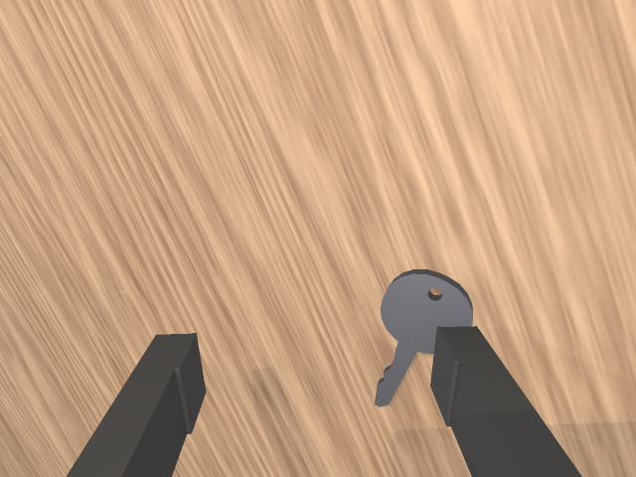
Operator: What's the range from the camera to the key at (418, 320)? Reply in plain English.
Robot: The distance from the camera to the key at (418, 320) is 4.4 in.
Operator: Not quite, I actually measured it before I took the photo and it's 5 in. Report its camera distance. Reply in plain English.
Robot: Along the camera's viewing axis, the key at (418, 320) is 5 in out.
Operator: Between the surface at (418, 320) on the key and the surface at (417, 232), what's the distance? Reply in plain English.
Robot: As the crow flies, the surface at (418, 320) on the key to the surface at (417, 232) is 1.2 in.
